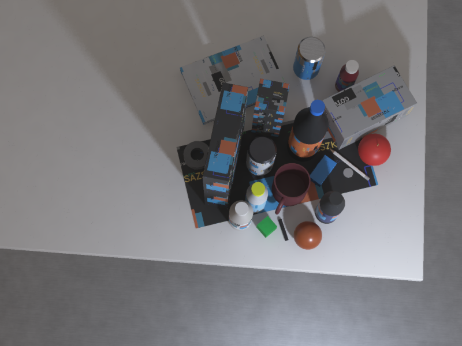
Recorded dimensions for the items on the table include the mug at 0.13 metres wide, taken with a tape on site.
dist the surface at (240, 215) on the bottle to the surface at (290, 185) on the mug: 0.27 metres
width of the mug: 0.13 metres
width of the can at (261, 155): 0.09 metres
